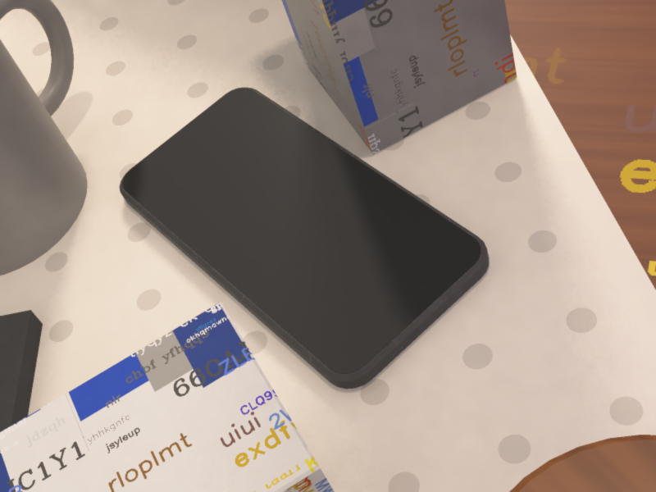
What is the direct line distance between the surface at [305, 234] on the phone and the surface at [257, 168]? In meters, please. 0.044 m
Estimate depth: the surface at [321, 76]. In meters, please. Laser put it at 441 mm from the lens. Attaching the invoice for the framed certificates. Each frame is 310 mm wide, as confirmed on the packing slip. 0.441 m
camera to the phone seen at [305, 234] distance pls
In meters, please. 0.392 m
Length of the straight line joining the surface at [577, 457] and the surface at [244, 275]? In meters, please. 0.217 m
